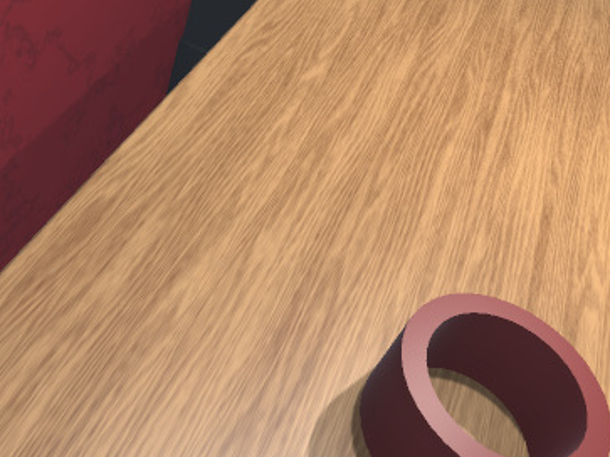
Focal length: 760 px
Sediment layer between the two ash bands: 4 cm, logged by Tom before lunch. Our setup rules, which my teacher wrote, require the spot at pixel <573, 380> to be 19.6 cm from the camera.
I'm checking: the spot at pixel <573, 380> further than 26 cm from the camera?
yes

